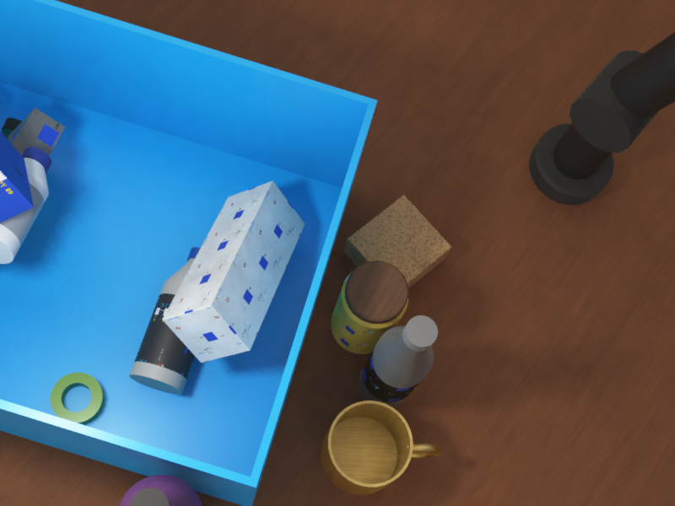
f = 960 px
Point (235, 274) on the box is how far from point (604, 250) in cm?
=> 48.1 cm.
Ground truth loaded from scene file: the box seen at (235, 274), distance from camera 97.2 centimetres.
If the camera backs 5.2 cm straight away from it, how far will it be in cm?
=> 102.4 cm.
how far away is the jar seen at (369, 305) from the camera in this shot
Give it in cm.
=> 97.7 cm.
